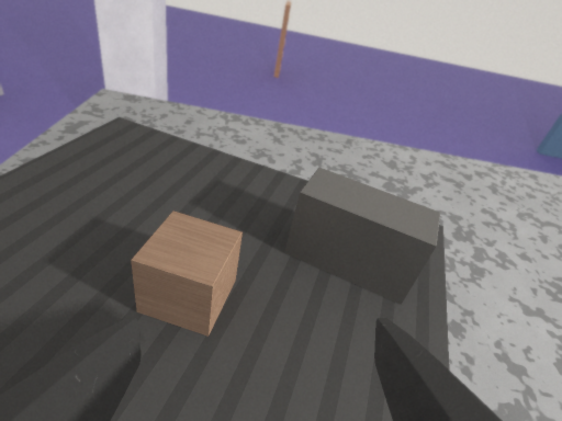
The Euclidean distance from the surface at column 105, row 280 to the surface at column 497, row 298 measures 0.255 m.
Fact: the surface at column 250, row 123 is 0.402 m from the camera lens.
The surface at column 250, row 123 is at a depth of 0.402 m.
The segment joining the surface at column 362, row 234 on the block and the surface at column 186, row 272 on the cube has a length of 0.104 m.
